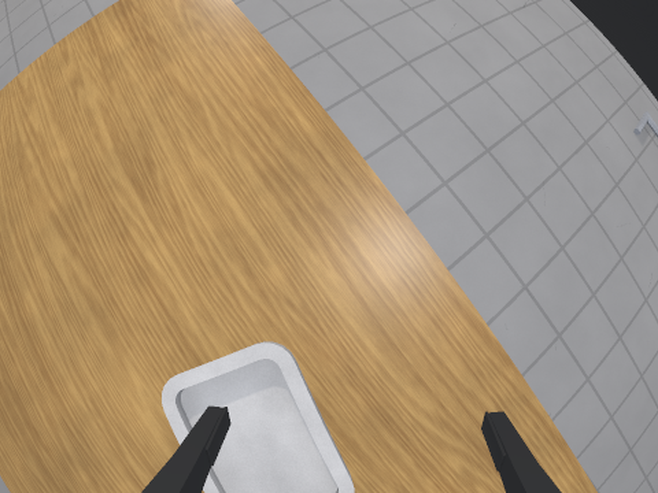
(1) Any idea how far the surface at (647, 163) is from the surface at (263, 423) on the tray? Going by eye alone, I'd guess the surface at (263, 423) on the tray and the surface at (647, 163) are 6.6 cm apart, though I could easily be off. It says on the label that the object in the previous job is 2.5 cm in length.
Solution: 31.5 cm
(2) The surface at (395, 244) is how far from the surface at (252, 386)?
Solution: 10.2 cm
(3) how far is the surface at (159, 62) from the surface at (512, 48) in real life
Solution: 24.1 cm
